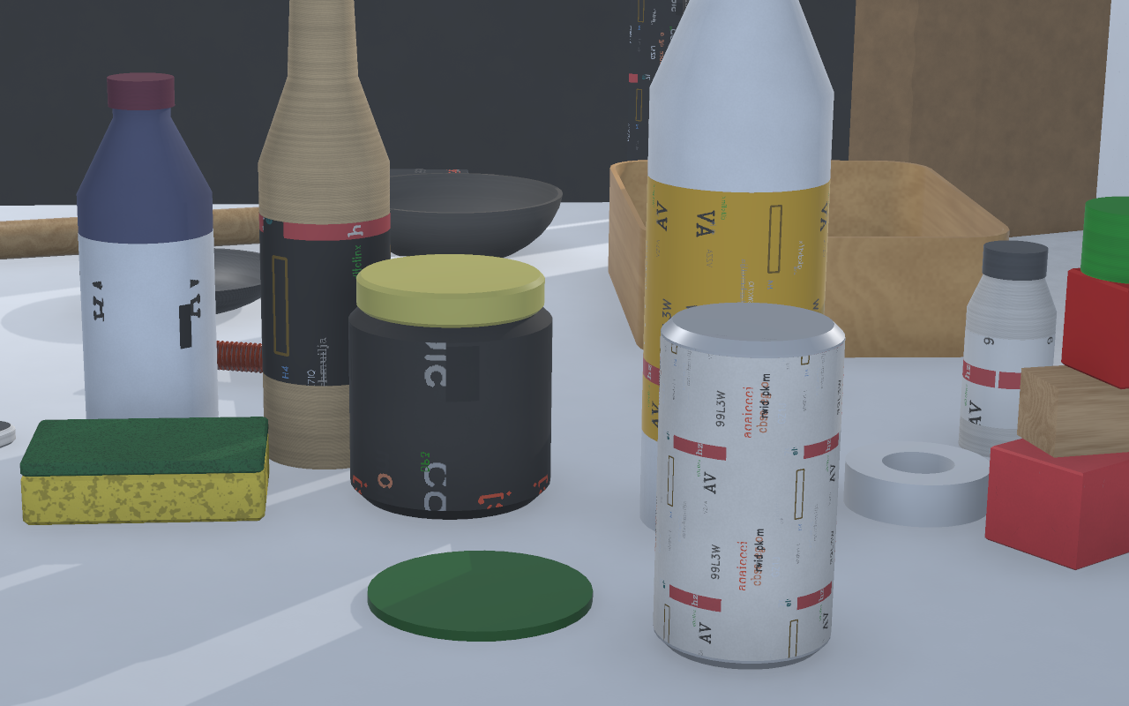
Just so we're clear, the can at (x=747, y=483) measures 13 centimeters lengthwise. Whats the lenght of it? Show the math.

Physical size: about 13.0 cm (your figure)
There's nothing to calculate: the length is 13.0 cm.
